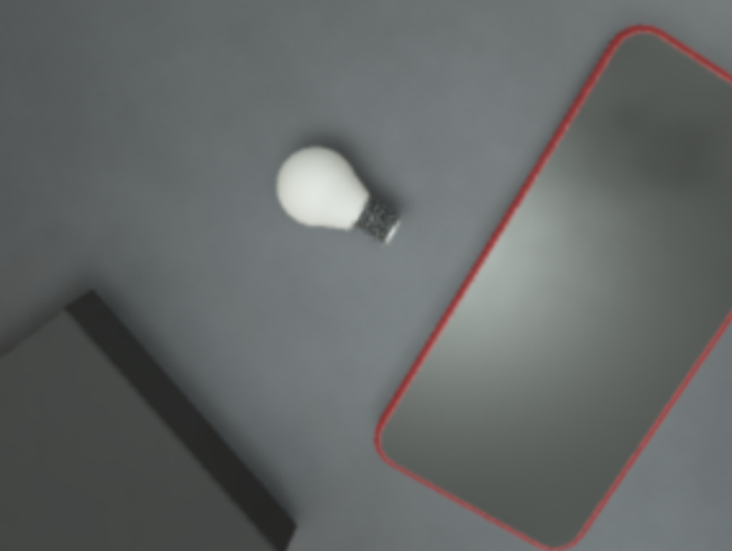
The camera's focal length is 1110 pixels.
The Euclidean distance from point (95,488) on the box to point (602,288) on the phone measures 16.5 centimeters.
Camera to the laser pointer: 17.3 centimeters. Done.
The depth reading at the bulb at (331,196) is 32.1 centimeters.
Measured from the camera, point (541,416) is 34.1 centimeters away.
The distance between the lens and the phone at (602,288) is 32.9 centimeters.
